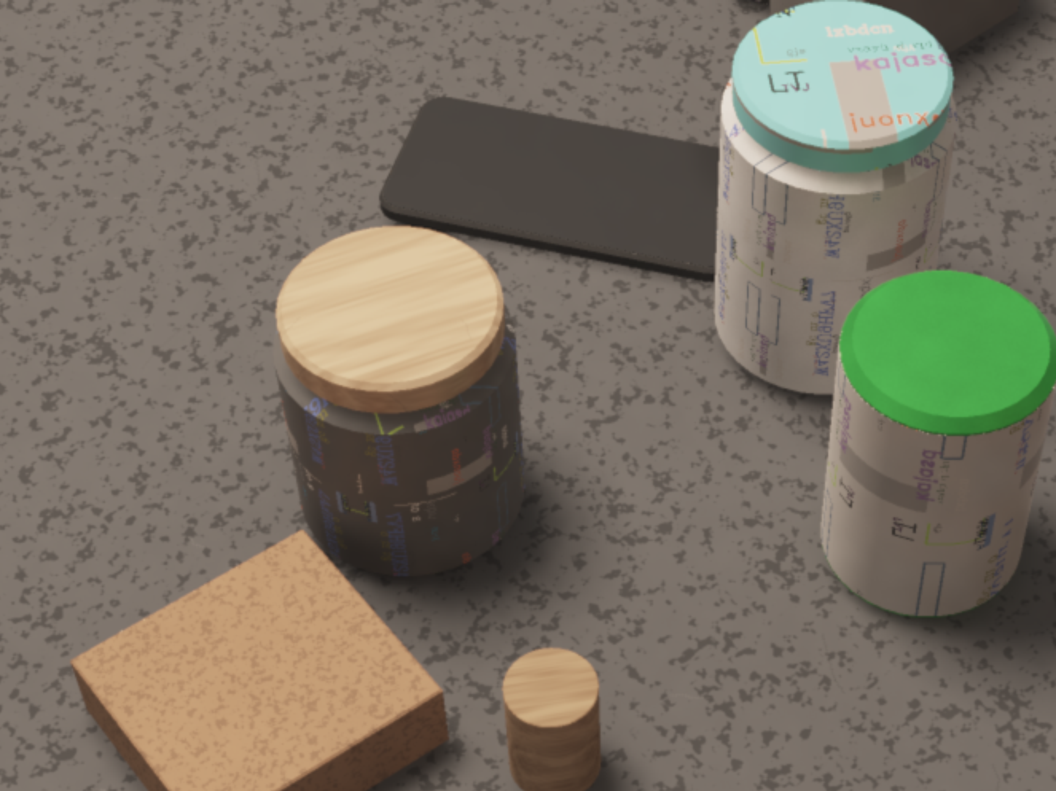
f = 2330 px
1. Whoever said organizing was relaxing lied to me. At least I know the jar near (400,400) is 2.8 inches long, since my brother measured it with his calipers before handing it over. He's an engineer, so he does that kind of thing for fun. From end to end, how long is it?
Using the given value, 2.8 inches.
